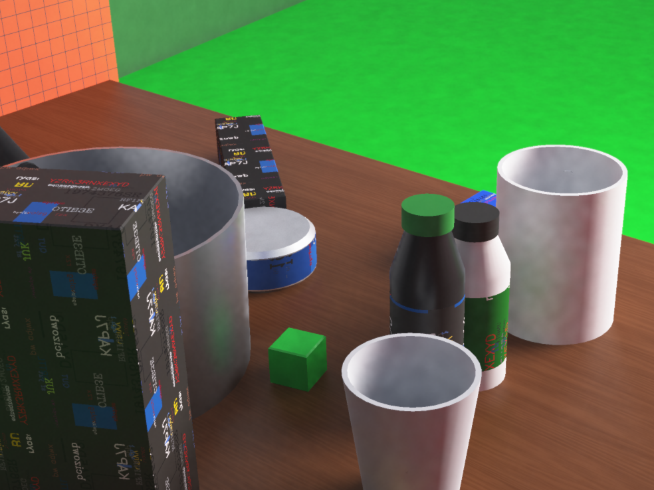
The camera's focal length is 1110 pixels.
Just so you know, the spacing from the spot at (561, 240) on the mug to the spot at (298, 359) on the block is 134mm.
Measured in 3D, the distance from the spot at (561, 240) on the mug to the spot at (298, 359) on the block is 134mm.
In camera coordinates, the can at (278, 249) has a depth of 587mm.
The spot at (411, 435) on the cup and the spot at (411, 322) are 73mm apart.
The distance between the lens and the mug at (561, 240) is 516mm.
